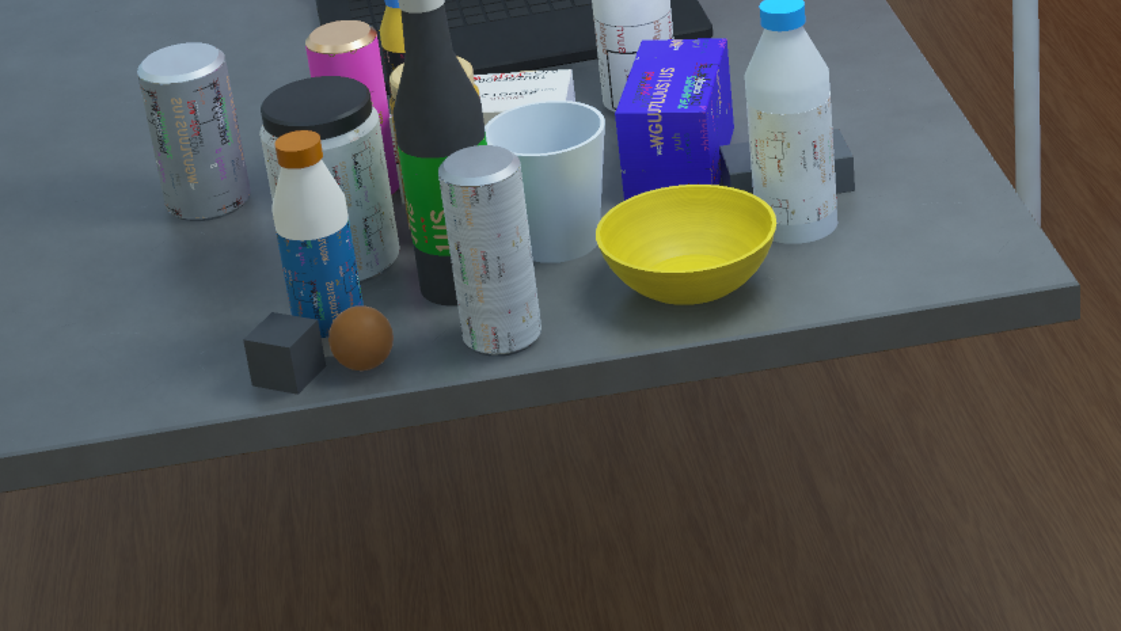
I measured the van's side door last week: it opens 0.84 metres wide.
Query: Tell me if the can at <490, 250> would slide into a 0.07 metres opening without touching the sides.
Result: Yep.
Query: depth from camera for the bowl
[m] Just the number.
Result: 1.62
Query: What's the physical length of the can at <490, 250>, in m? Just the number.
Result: 0.14
